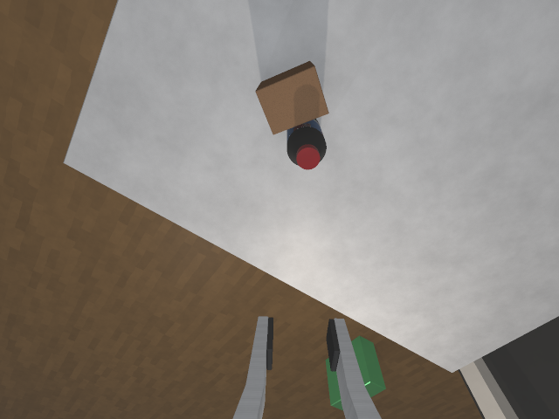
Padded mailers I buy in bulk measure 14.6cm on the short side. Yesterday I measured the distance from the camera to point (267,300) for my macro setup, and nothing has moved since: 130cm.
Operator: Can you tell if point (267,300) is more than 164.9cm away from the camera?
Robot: nope
